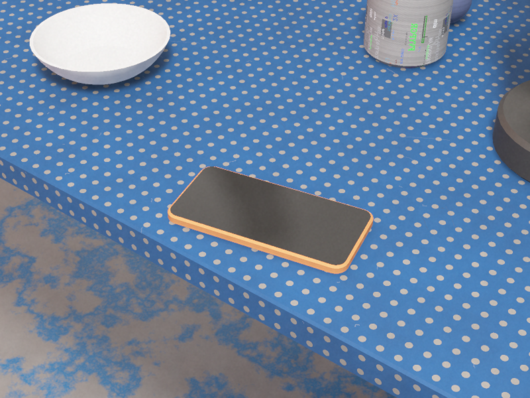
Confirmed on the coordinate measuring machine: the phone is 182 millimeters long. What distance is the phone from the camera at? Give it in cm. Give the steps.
Real span ~ 18.2 cm (as stated)
Opposite edges: (184, 190), (360, 245)
Span in pixels = sqrt((360 - 184)**2 + (245 - 190)**2) = 184 px
Focal length ~ 900 px
Depth = focal length * real span / span in pixels = 900 * 18.2 / 184 = 89.0 cm
